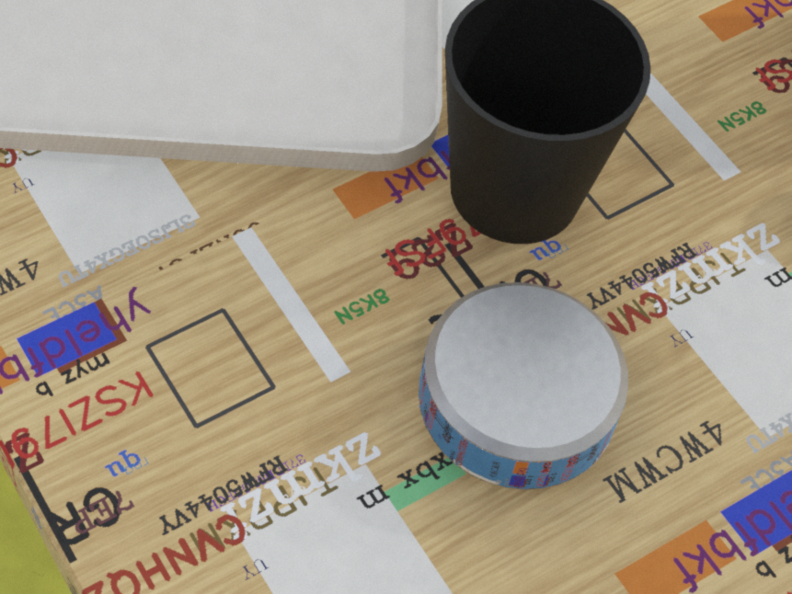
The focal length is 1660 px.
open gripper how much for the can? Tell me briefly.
For the can, the width is 3.3 in.
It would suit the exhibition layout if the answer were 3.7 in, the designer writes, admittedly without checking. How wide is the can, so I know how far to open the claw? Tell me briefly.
The width across the can works out to 3.3 in.
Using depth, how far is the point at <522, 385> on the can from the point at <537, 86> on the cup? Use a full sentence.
Going straight from the point at <522, 385> on the can to the point at <537, 86> on the cup covers 6.1 in.
